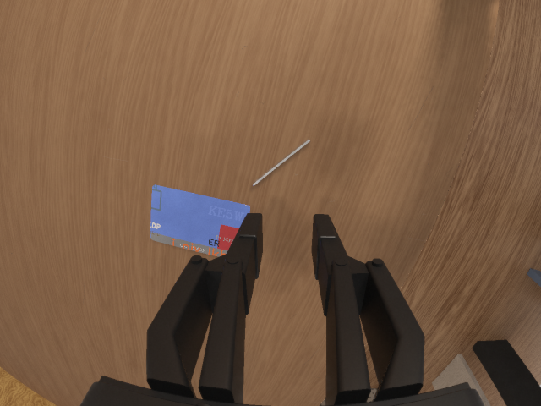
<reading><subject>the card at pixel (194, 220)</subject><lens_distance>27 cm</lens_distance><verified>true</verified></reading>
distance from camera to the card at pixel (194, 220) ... 27 cm.
